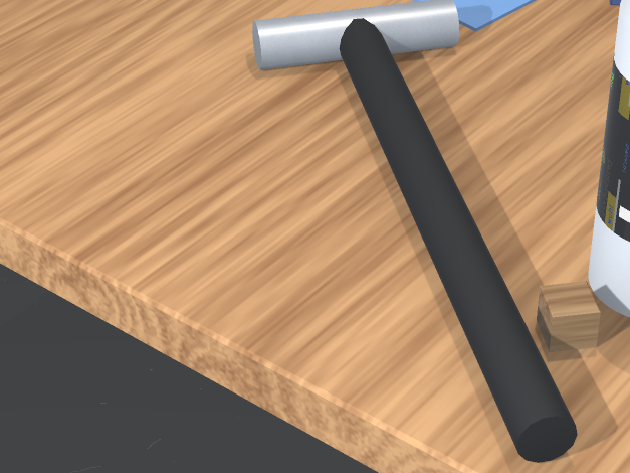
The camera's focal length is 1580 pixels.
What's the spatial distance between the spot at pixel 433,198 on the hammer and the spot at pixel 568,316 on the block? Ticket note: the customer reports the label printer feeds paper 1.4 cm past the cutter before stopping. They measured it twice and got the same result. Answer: 9.4 cm
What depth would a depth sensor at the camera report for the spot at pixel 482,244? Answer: 69.9 cm
